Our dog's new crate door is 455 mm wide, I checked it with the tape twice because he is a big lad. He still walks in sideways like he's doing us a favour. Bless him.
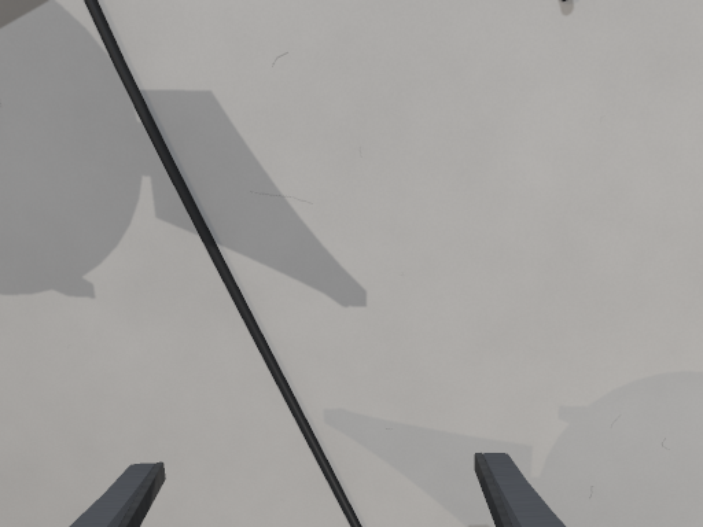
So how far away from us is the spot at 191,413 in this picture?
Close to 186 mm.
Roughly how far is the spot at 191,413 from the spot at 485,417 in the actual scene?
~105 mm
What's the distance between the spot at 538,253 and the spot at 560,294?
It comes to 16 mm.
